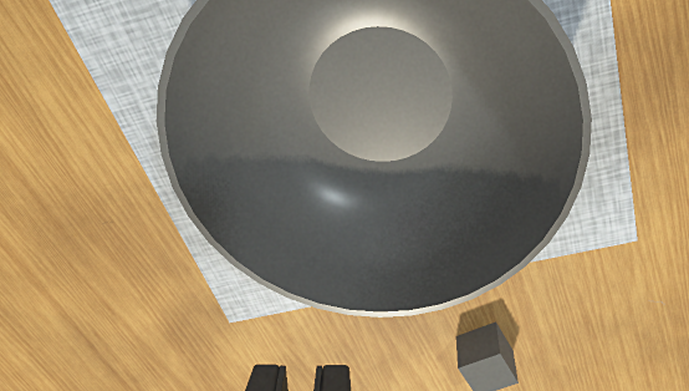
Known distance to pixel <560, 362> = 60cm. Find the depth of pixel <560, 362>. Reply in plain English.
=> Pixel <560, 362> sits 60cm from the camera.
